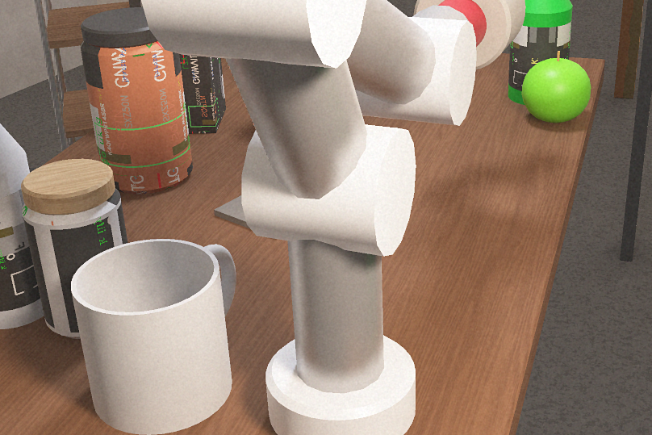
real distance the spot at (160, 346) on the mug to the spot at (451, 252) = 285 mm
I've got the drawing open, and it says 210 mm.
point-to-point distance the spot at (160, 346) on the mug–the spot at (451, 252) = 210 mm
